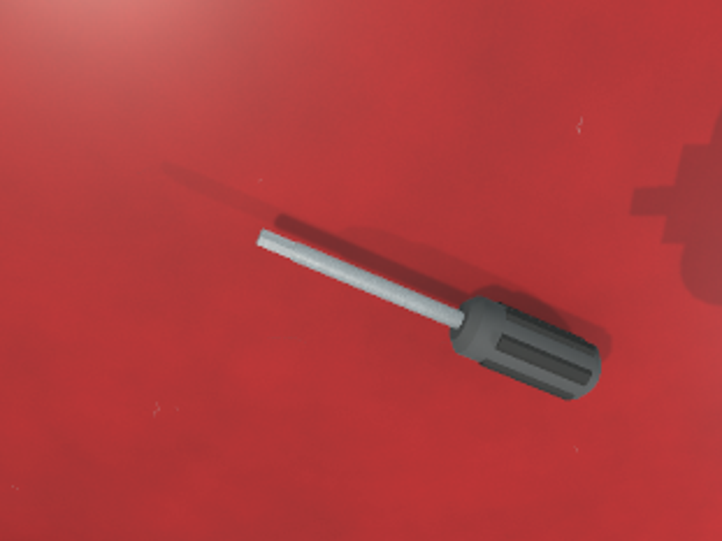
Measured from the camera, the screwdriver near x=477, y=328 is 20.9 centimetres away.
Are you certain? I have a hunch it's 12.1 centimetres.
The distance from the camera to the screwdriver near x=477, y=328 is 20.9 centimetres.
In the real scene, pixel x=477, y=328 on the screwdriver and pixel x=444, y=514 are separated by 9.8 centimetres, point to point.
